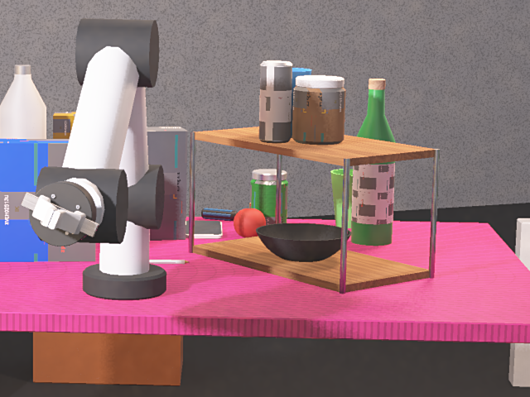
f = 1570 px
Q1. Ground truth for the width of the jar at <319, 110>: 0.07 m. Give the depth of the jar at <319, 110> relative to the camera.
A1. ~2.13 m

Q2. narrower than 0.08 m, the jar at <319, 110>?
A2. yes

